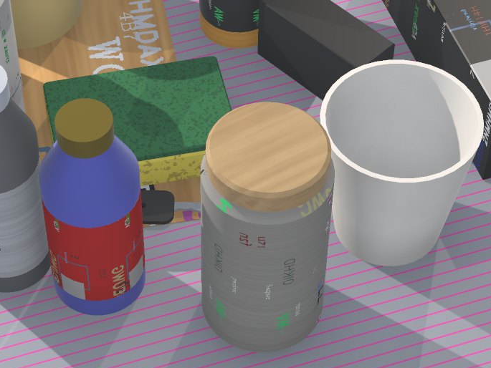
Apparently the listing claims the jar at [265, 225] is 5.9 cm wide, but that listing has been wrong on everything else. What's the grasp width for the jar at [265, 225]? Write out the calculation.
Distance from the camera ≈ 83.2 cm
Opposite edges: (201, 226), (329, 226)
Size in pixels = 329 − 201 = 128 px
Focal length ≈ 1600 px
Real size = distance from the camera × size in pixels / focal length = 83.2 × 128 / 1600 = 6.7 cm
